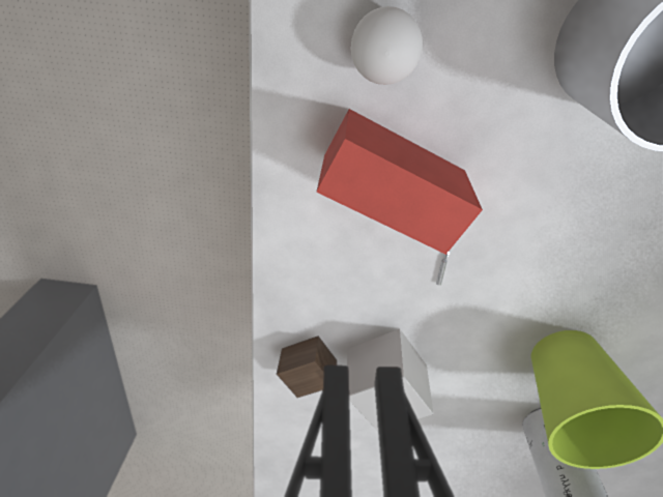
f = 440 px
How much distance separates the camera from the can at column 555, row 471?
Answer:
41.4cm.
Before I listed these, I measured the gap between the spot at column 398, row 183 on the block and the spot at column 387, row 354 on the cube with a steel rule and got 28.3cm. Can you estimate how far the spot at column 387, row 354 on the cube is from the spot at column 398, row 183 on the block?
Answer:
28.3cm.
